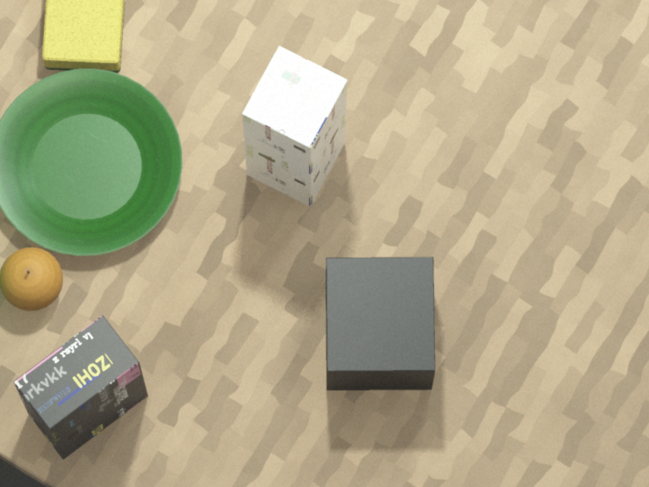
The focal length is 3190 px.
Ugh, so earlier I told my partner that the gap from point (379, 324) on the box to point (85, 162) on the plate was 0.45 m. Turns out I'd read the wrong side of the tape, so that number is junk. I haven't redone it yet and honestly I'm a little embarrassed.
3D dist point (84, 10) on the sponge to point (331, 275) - 0.37 m
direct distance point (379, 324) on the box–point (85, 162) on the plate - 0.34 m
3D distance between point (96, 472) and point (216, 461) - 0.11 m
